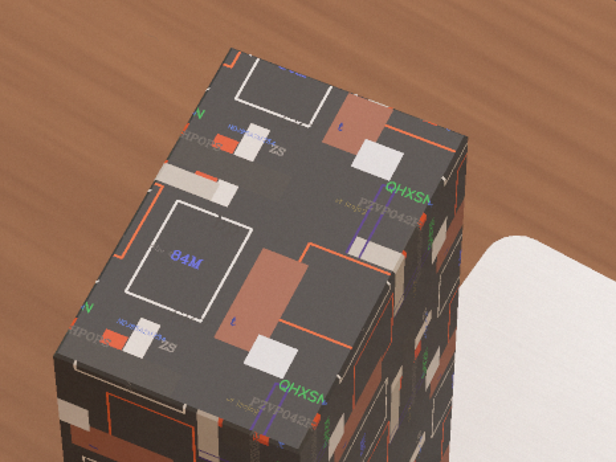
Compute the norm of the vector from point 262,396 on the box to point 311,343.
~1.8 centimetres
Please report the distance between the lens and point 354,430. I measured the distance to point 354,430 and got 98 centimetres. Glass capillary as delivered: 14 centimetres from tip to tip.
98 centimetres
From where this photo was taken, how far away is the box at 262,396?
~94 centimetres
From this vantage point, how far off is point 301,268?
~95.9 centimetres
